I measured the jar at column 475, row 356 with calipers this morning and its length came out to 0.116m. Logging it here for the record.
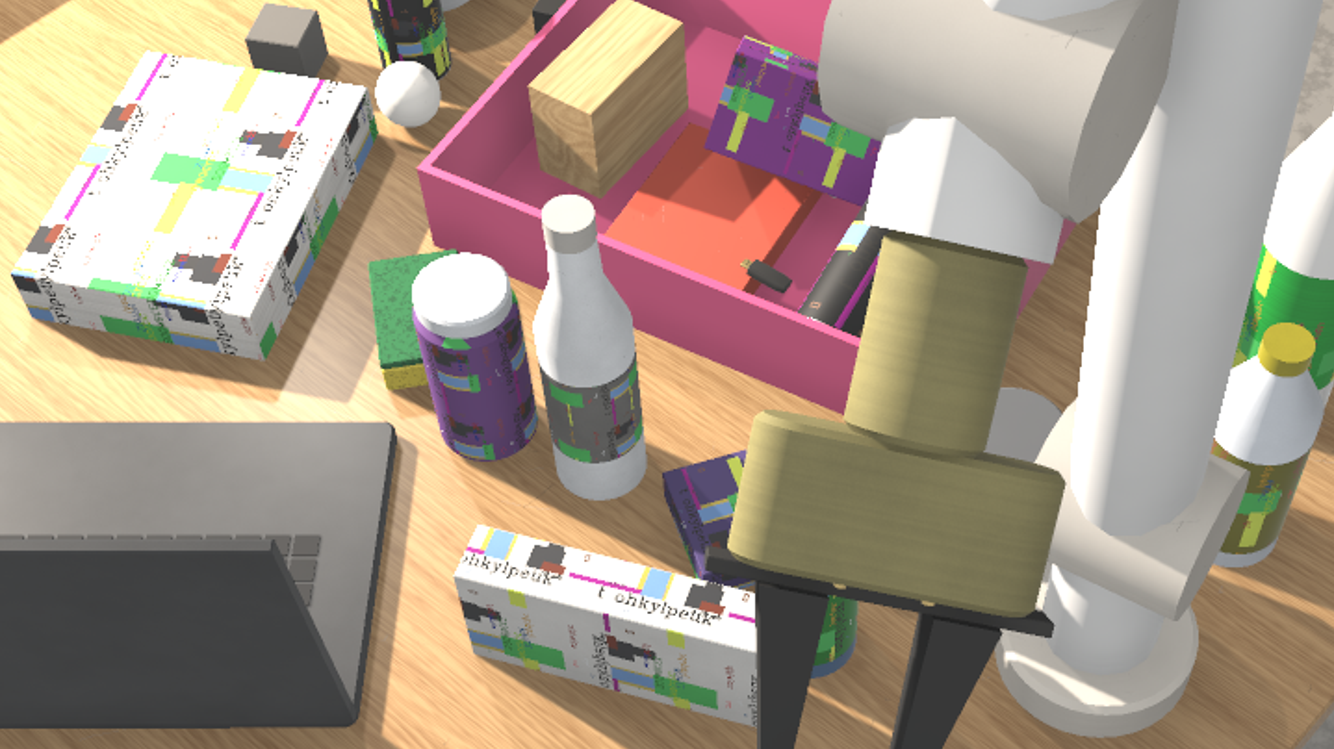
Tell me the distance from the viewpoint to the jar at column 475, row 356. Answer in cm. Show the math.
Real size = 11.6 cm, as given
Endpoints: (454, 254), (494, 458)
Size in pixels = √((494 − 454)² + (458 − 254)²) = 208 px
Focal length ≈ 1910 px
Distance from the camera = focal length × real size / size in pixels = 1910 × 11.6 / 208 = 106.5 cm
